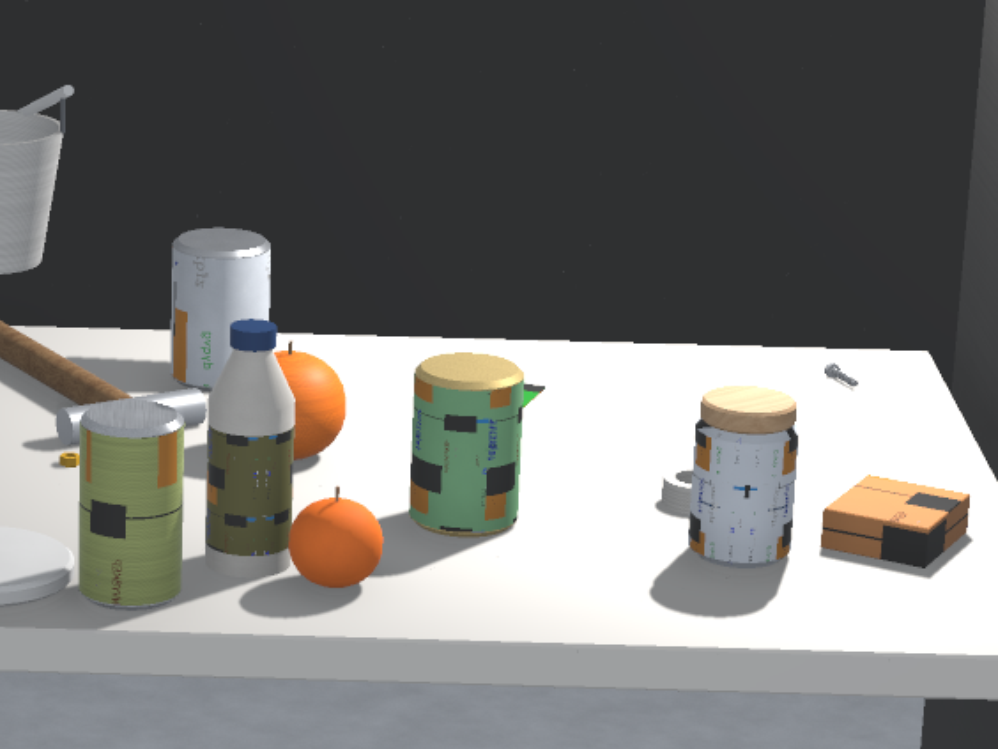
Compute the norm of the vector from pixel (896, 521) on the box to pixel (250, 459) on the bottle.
0.44 metres

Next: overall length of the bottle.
0.17 metres

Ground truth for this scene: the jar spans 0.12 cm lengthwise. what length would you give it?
I think there's been a mix-up: it looks like 0.12 metres, not 0.12 cm.

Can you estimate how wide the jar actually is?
0.07 metres

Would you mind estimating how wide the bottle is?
0.05 metres

